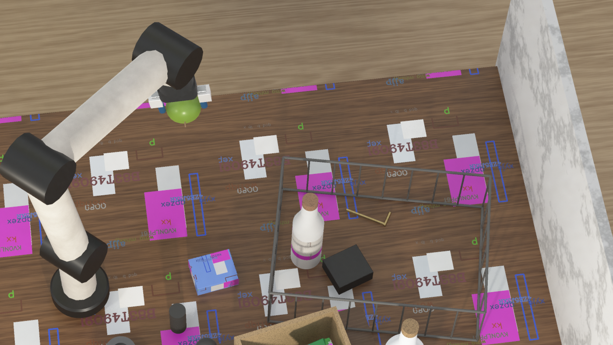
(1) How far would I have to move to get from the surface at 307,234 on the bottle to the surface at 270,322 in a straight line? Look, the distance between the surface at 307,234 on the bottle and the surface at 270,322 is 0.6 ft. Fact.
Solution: 0.6 ft
